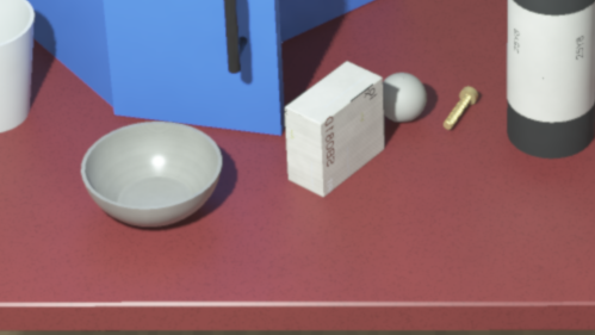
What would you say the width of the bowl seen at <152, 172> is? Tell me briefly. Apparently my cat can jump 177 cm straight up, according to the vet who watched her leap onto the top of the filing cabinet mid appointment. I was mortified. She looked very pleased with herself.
Probably around 11 cm.

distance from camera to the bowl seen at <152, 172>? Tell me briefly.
Close to 216 cm.

